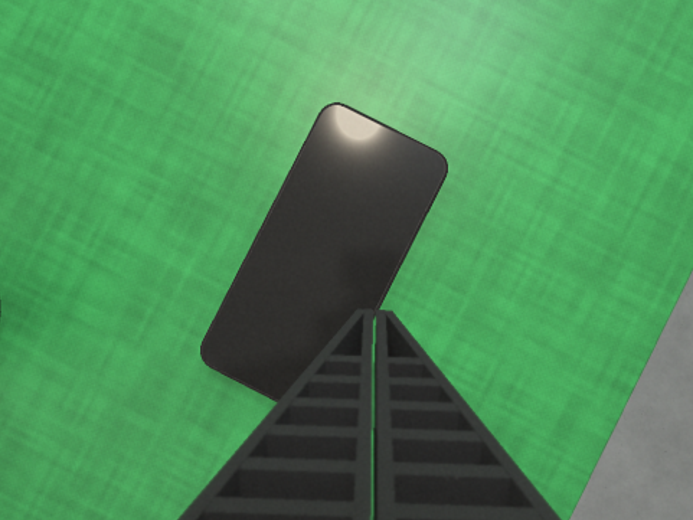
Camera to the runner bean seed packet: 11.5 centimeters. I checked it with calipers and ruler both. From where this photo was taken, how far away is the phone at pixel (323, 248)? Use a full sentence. The distance from the camera to the phone at pixel (323, 248) is 23.7 centimeters.
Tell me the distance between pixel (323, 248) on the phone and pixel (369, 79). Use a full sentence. Taking depth into account, pixel (323, 248) on the phone and pixel (369, 79) are 9 centimeters apart.
